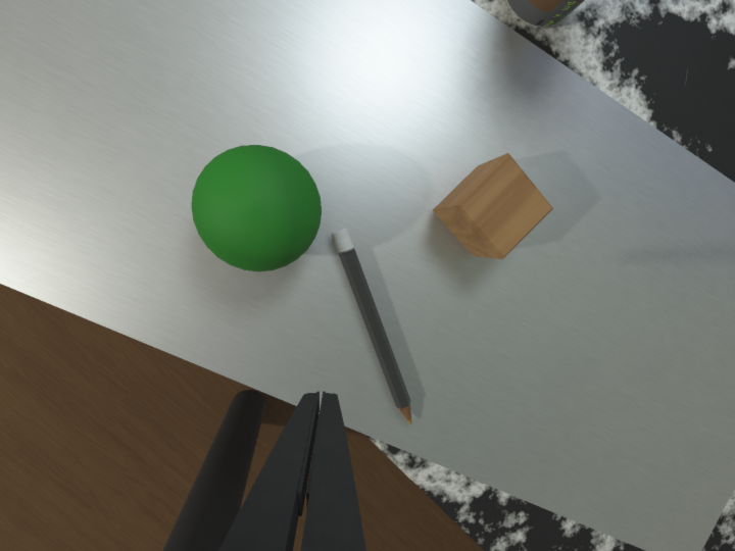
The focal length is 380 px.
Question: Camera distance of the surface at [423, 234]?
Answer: 256 mm

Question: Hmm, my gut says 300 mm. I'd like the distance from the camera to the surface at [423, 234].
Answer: 256 mm

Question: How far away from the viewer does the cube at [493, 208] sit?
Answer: 217 mm

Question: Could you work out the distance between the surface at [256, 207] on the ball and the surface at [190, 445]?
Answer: 1054 mm

